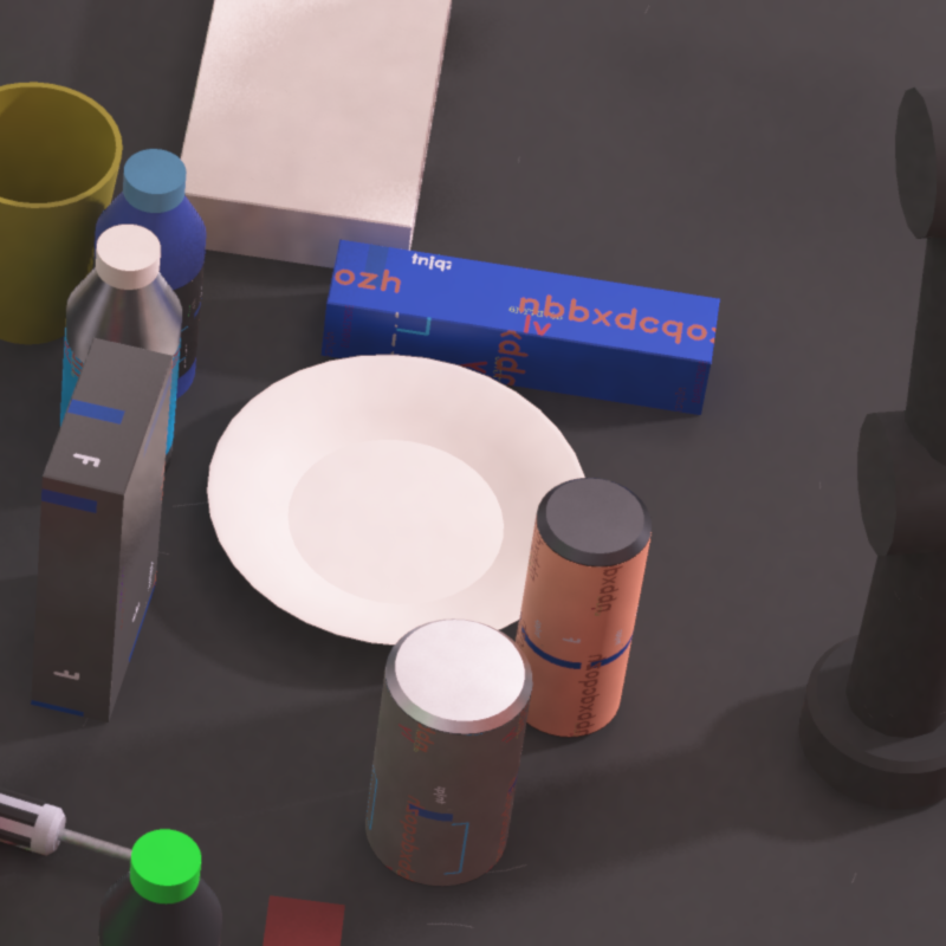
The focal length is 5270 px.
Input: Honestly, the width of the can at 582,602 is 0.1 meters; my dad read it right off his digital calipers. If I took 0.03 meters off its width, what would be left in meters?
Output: 0.07 meters
